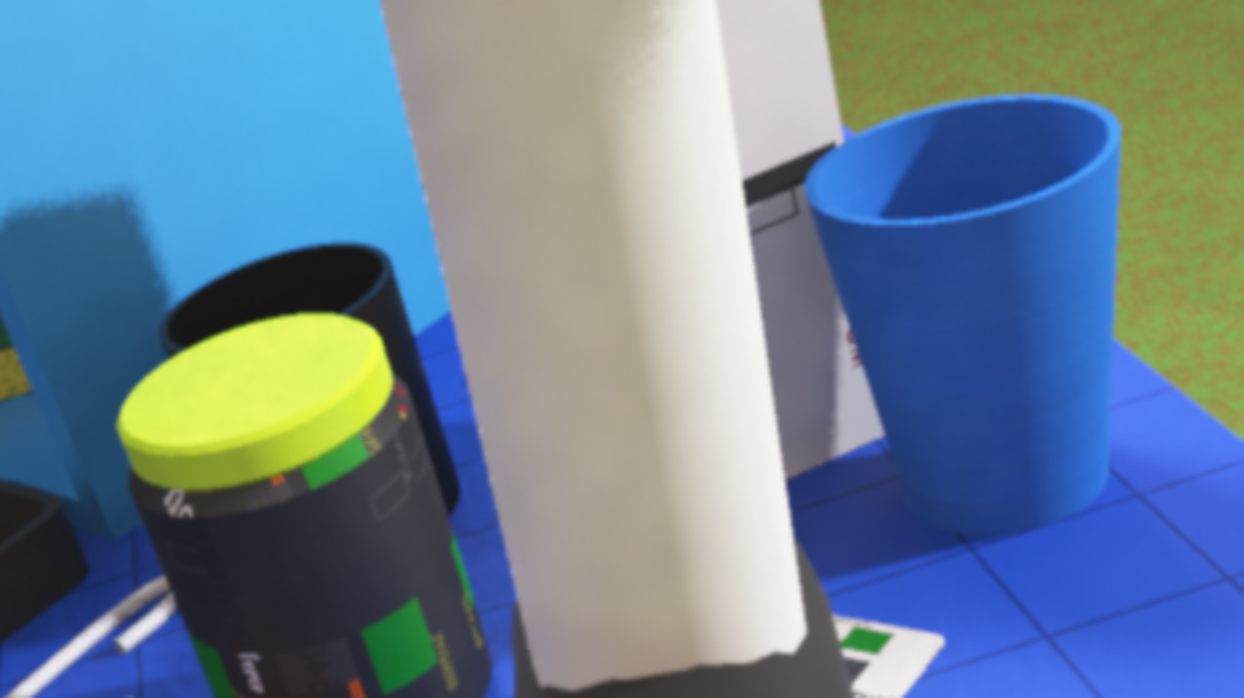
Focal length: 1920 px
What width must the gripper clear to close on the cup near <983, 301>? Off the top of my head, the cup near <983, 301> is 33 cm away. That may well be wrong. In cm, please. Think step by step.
Depth ~ 57.0 cm
Edge pixels: (845, 315), (1112, 315)
Span in pixels = 1112 - 845 = 267 px
Actual span = depth * span in pixels / focal length = 57.0 * 267 / 1920 = 7.9 cm
